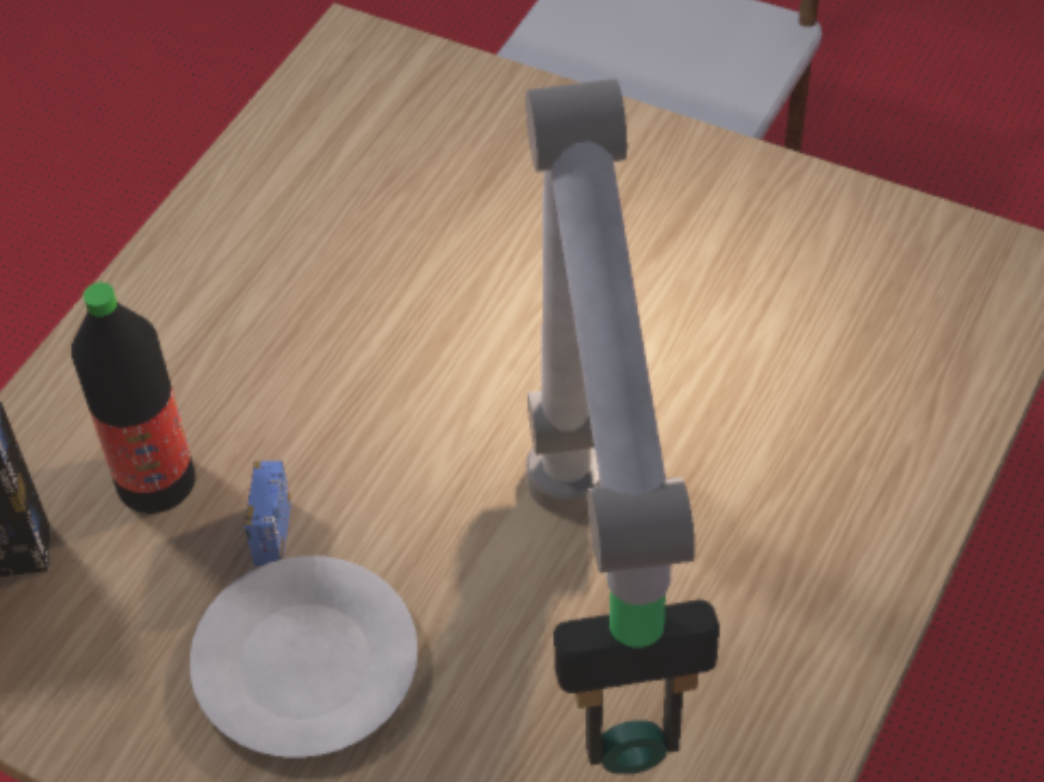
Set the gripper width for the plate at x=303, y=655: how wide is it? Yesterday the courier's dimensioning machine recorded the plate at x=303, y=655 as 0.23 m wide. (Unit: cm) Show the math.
Actual size ≈ 23.0 cm (your figure)
No estimate is needed, so the answer is 23.0 cm.
